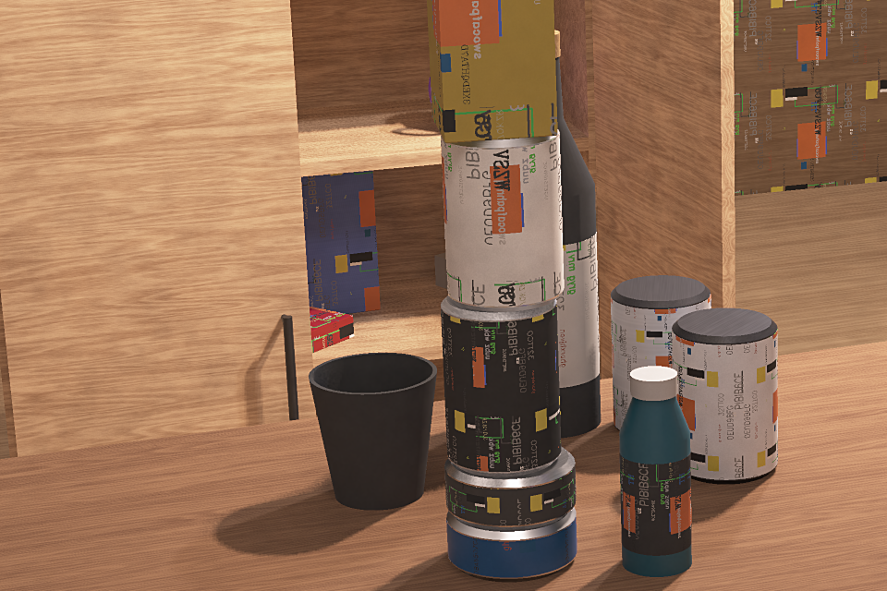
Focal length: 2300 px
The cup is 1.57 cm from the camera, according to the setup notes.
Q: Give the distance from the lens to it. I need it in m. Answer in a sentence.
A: It looks closer to 1.57 m, so I'd double-check that 1.57 cm.
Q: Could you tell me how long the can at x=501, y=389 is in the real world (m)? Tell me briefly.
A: Around 0.11 m long.
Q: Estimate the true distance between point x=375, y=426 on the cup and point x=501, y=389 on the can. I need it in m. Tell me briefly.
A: 0.16 m or so.
